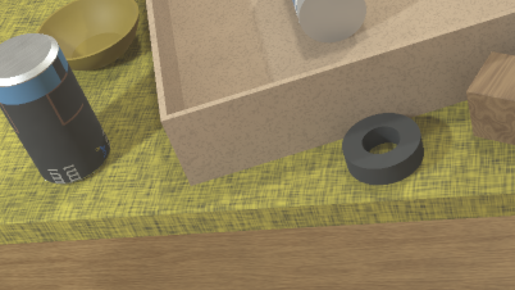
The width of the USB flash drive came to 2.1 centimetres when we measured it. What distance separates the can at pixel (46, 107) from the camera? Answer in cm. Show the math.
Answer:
True size ~ 6.4 cm
Endpoints: (13, 128), (80, 88)
Size in the image = sqrt((80 - 13)**2 + (128 - 88)**2) = 78 px
Focal length ~ 990 px
Depth = focal length * true size / size in the image = 990 * 6.4 / 78 = 81.2 cm
